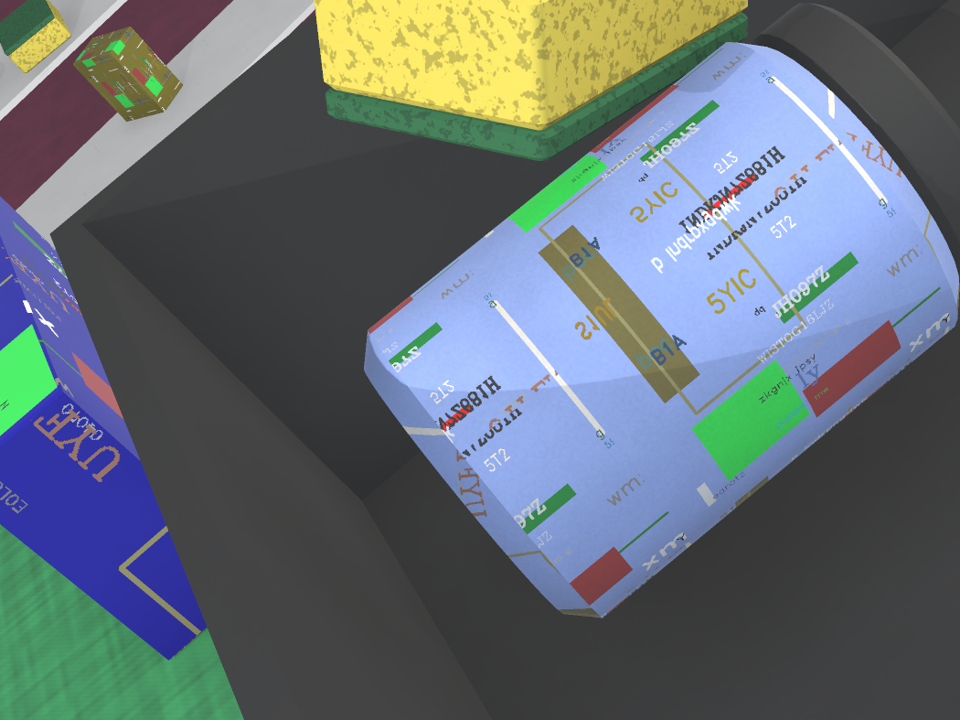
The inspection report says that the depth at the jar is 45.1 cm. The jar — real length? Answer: The longest visible dimension of the jar is 16.3 cm.
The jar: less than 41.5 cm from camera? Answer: no
